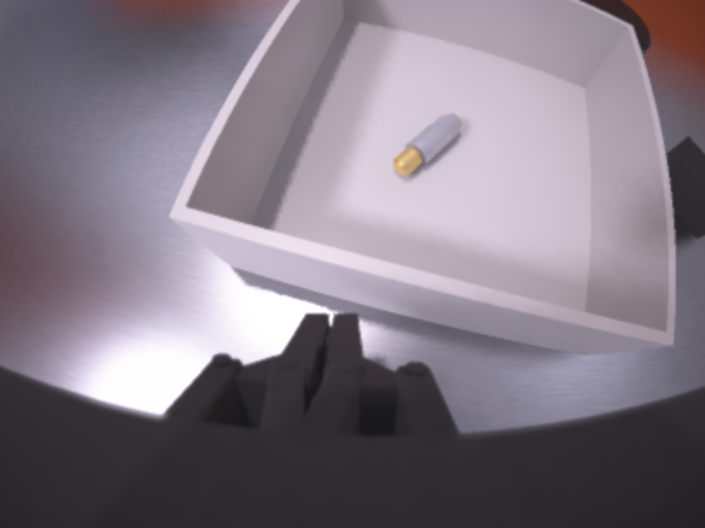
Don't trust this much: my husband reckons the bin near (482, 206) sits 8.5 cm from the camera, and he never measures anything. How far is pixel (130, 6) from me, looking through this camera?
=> about 26 cm
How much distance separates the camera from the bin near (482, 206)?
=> about 19.8 cm
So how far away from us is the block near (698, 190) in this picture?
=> about 16.9 cm
